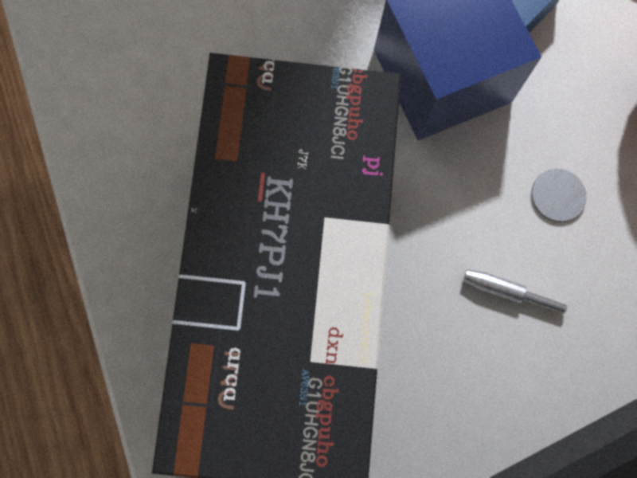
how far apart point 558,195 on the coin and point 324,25 122 millimeters
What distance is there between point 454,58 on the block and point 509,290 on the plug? They're about 93 millimeters apart.
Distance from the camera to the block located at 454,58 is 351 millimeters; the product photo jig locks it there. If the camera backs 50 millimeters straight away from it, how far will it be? That would be 401 millimeters.
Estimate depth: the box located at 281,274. Depth: 293 millimeters.
